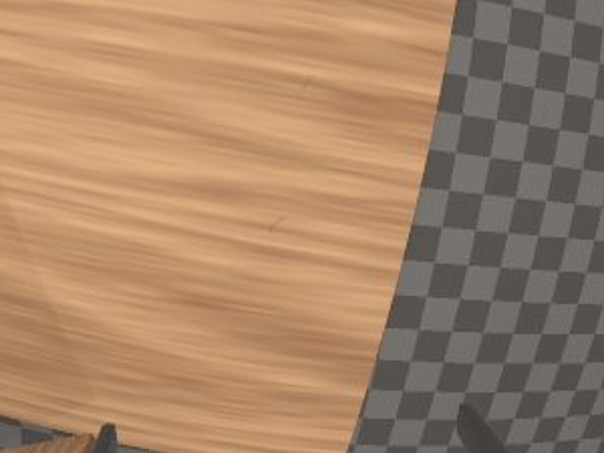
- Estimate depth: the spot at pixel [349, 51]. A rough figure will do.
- 6 in, roughly.
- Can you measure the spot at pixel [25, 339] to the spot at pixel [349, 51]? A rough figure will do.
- I'd say 5 in.
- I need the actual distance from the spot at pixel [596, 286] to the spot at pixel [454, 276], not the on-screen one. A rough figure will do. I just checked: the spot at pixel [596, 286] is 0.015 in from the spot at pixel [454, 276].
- Roughly 2 in. The 0.015 in figure must have the wrong number or unit.
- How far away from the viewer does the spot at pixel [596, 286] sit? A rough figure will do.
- 7 in from the camera.
